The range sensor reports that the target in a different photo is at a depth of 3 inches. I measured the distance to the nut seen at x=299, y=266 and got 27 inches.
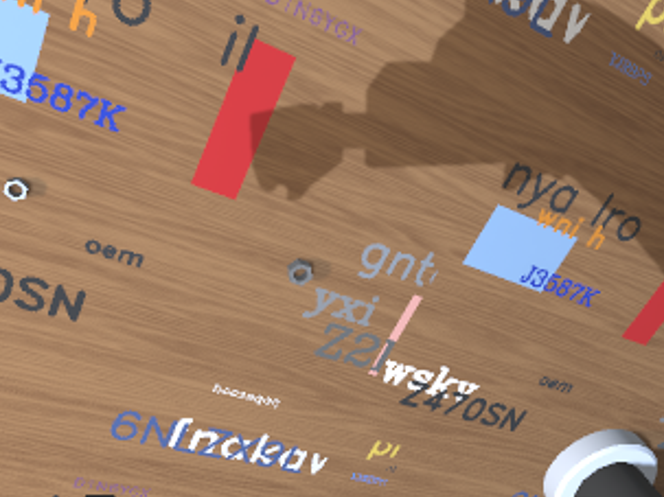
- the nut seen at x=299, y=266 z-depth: 27 inches
